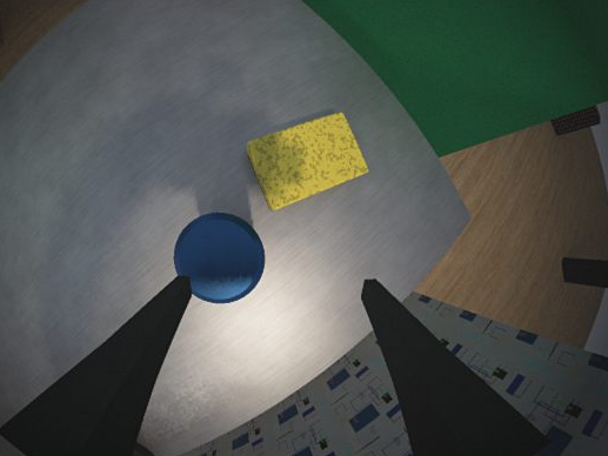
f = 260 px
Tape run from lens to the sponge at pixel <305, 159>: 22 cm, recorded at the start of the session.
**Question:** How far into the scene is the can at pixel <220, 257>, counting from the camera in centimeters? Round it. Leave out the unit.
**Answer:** 12

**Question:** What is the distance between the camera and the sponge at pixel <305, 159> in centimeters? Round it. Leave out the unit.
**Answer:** 22

